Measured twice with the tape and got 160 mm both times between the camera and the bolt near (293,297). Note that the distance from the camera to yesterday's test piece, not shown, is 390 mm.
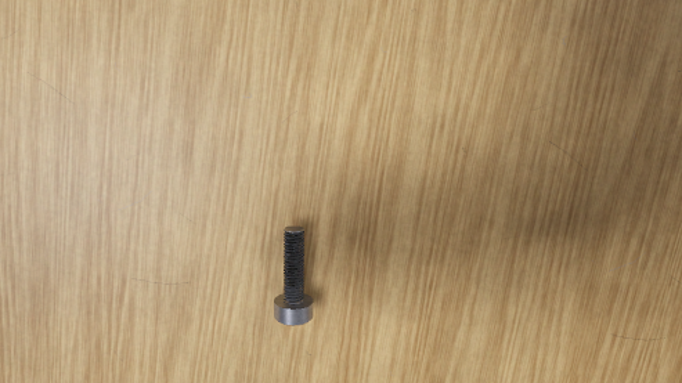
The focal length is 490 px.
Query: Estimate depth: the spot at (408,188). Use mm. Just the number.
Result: 166
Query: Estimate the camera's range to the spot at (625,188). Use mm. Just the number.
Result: 172
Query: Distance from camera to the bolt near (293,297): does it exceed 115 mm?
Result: Yes
